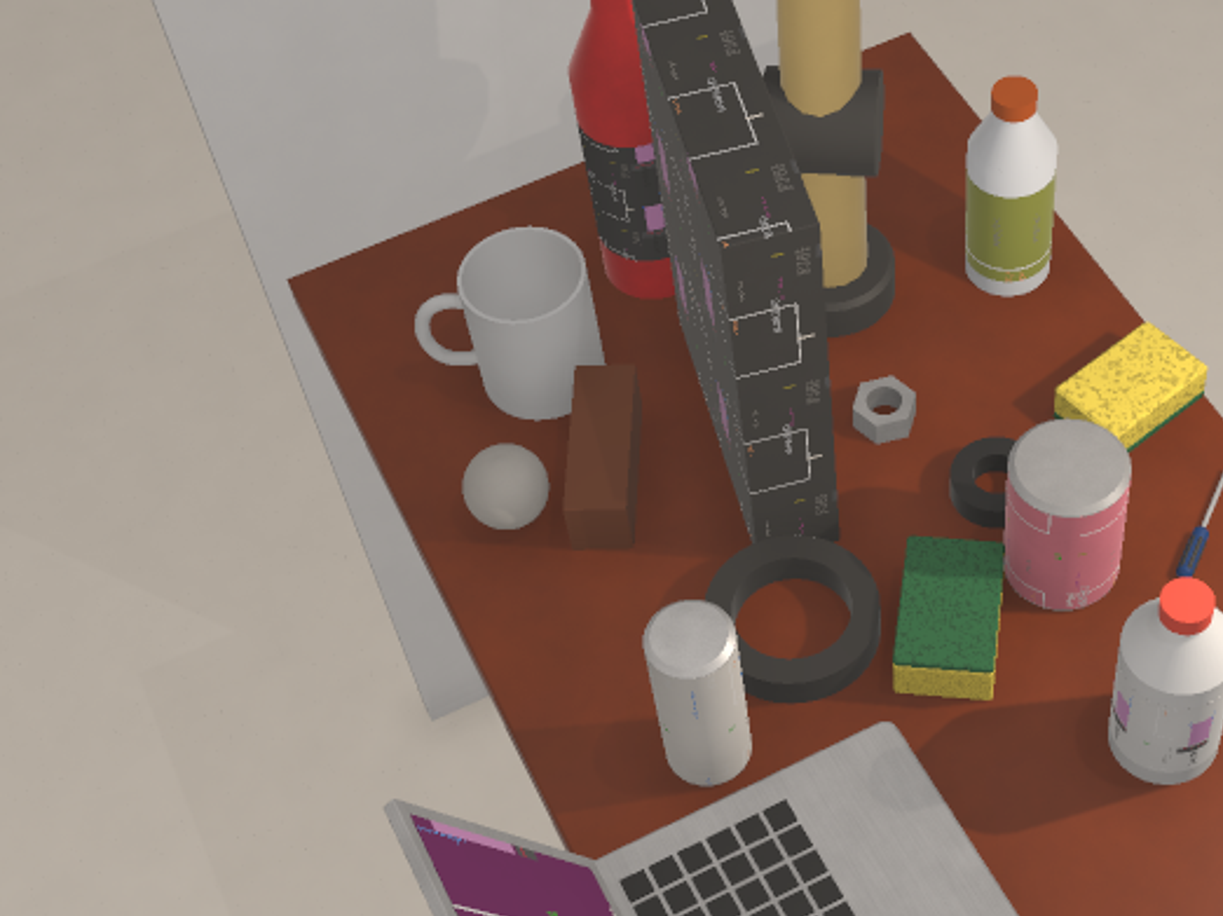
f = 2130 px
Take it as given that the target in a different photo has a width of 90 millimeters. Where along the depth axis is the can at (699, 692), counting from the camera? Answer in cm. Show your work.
Real size ≈ 5.0 cm
Edges: (654, 699), (740, 685)
Size in pixels = sqrt((740 - 654)^2 + (699 - 685)^2) = 87 px
Distance = focal length * real size / size in pixels = 2130 * 5.0 / 87 = 122.4 cm
